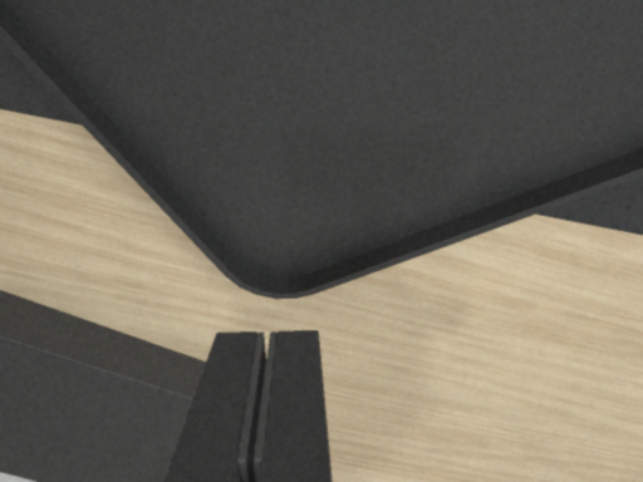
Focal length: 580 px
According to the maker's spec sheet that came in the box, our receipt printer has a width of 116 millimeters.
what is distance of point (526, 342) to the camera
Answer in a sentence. It's roughly 375 millimeters from the lens.
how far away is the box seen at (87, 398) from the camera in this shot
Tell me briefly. Estimated at 381 millimeters.
